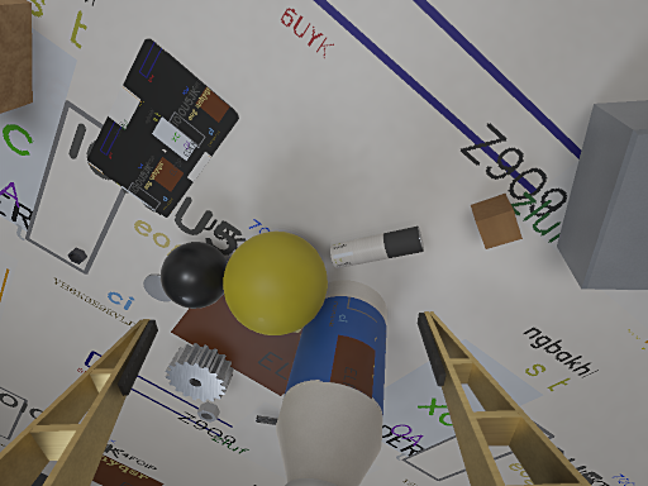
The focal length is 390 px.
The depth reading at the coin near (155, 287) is 272 mm.
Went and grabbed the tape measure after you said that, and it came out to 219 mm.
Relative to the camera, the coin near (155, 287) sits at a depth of 219 mm.
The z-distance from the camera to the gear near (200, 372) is 236 mm.
